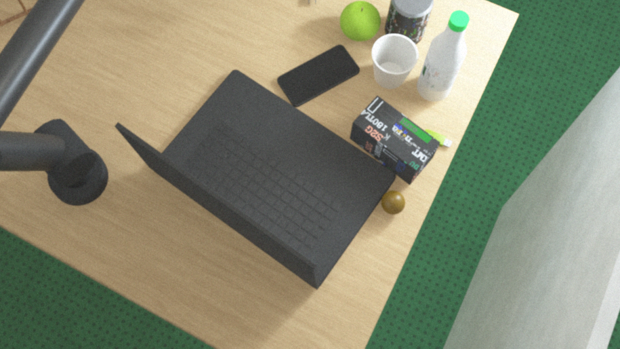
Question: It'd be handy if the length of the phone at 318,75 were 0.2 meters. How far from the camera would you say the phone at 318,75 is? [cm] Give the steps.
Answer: True span ≈ 14.2 cm
Opposite edges: (285, 93), (351, 57)
Span in the image = √((351 - 285)² + (93 - 57)²) = 75 px
Focal length ≈ 740 px
Depth = focal length × true span / span in the image = 740 × 14.2 / 75 = 140.1 cm
